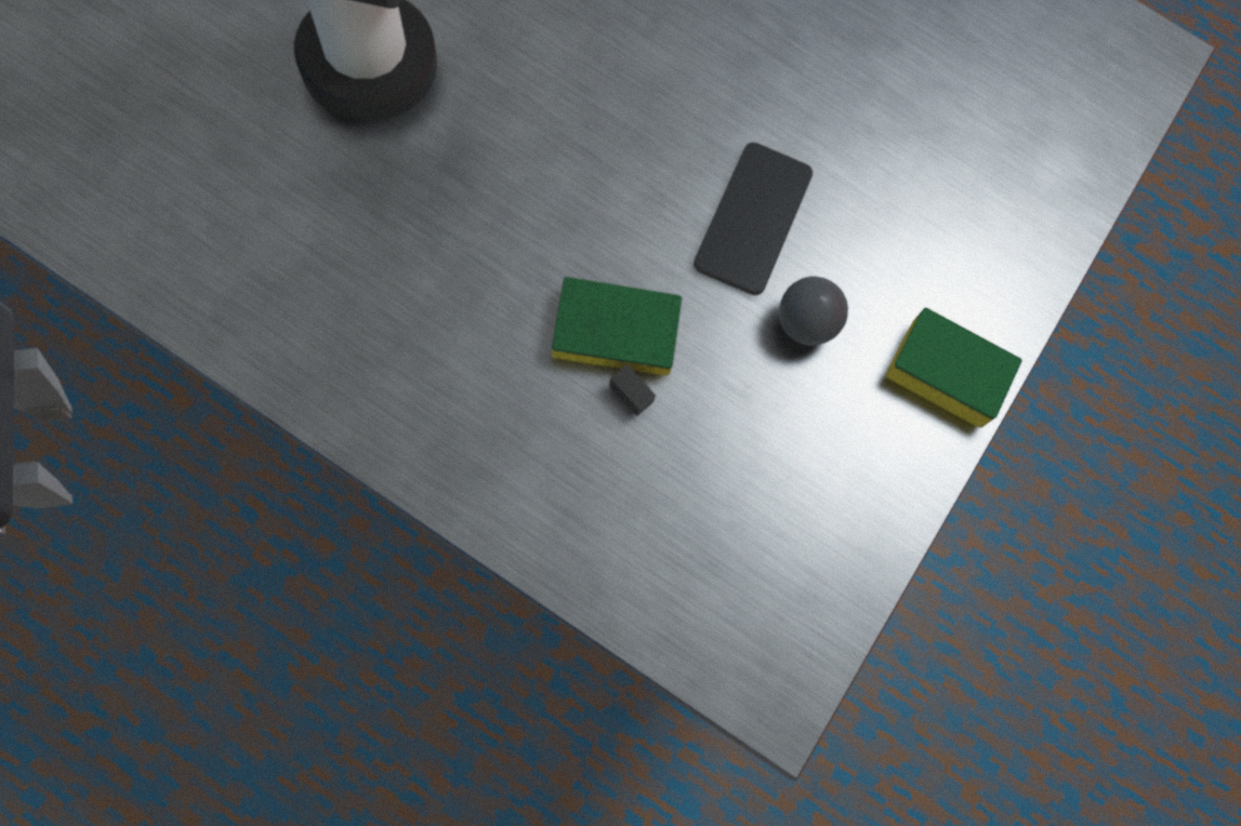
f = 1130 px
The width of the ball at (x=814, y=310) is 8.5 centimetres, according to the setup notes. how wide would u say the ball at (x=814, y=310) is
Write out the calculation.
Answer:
Actual size = 8.5 cm (from the question)
There's nothing to calculate: the width is 8.5 cm.
